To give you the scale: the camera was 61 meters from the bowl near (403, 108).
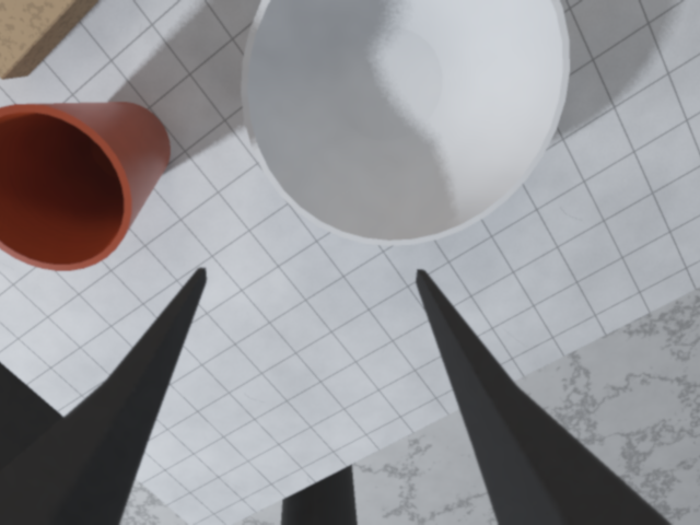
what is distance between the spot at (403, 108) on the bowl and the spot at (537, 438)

0.225 meters.

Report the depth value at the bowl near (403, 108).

About 0.275 meters, going by the photo. Is 61 meters a typo?

